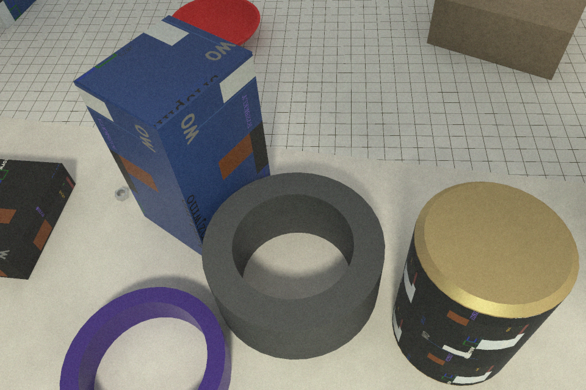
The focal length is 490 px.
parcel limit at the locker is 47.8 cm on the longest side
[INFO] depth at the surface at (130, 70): 27.7 cm.
